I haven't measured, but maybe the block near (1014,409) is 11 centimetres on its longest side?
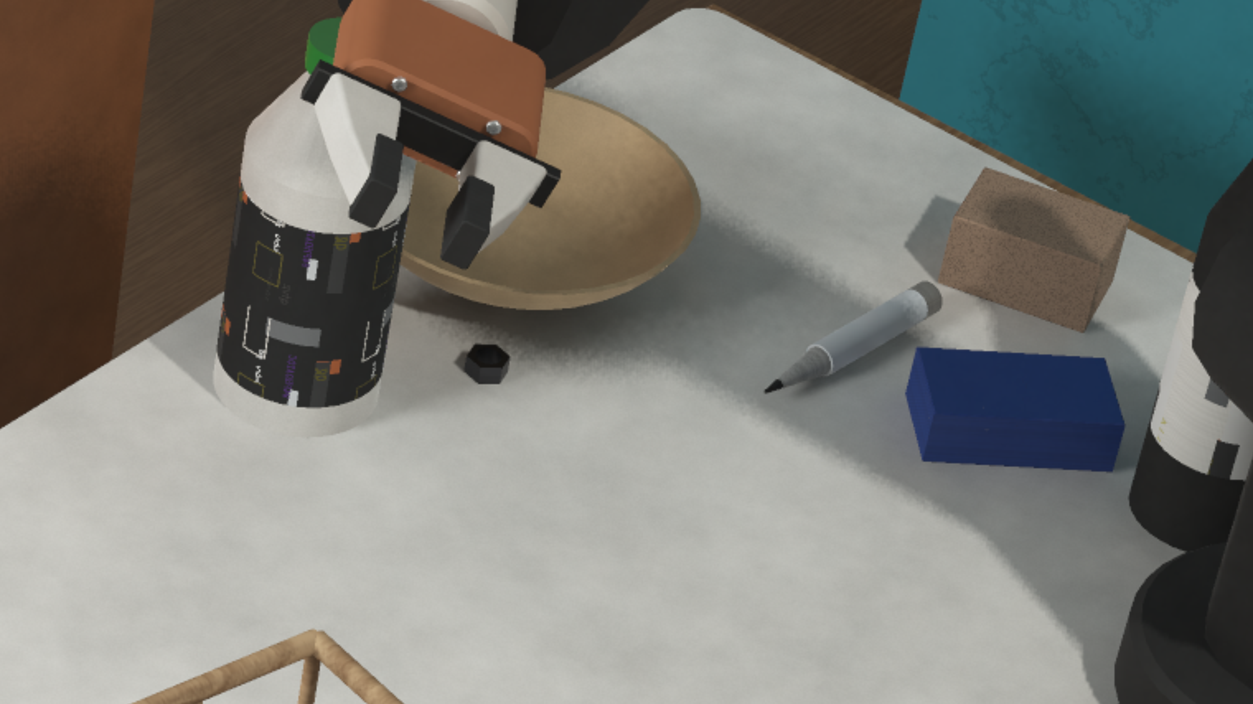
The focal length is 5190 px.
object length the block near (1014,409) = 9 centimetres.
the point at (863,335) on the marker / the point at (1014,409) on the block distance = 8 centimetres.
